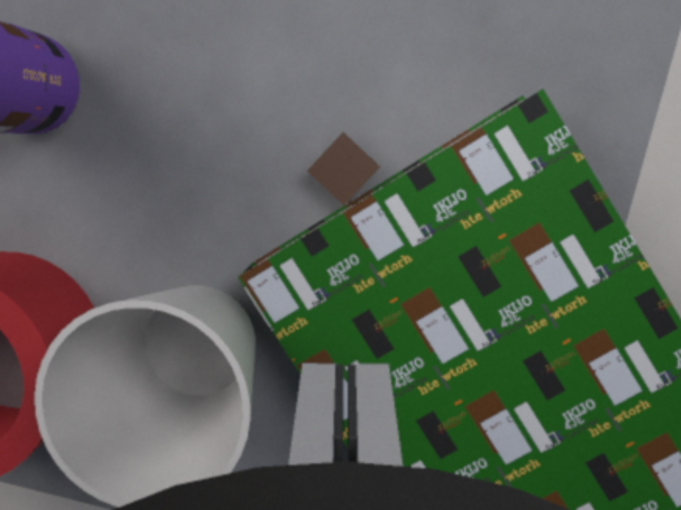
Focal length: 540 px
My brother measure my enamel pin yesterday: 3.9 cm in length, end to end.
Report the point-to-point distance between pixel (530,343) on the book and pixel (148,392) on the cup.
19.7 cm

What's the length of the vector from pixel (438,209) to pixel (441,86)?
6.8 cm

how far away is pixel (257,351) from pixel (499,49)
20.5 cm

